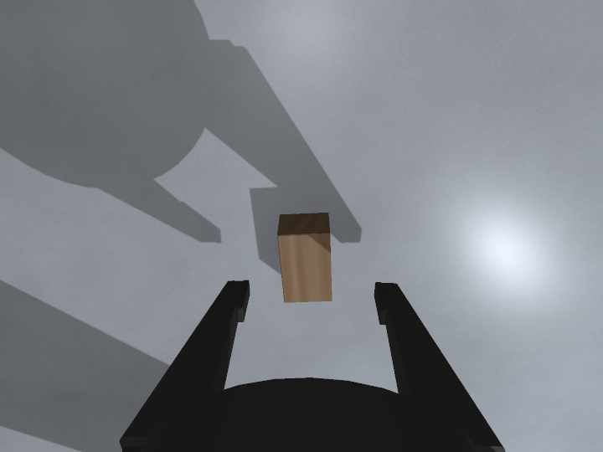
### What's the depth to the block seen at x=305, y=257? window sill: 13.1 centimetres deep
The camera depth at the block seen at x=305, y=257 is 15.6 centimetres.

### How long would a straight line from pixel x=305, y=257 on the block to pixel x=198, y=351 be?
Between pixel x=305, y=257 on the block and pixel x=198, y=351, the distance is 5.3 centimetres.

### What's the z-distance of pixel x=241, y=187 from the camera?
The depth of pixel x=241, y=187 is 15.9 centimetres.

